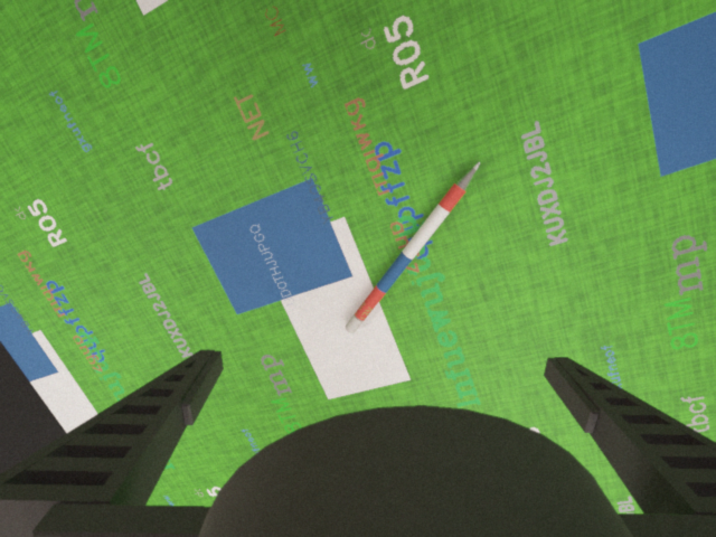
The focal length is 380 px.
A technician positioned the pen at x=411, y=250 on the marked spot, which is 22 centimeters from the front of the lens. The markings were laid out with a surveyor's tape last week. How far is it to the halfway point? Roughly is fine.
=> 11 centimeters
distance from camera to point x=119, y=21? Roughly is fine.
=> 21 centimeters
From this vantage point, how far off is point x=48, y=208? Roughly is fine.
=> 26 centimeters
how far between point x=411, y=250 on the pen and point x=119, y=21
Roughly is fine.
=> 21 centimeters
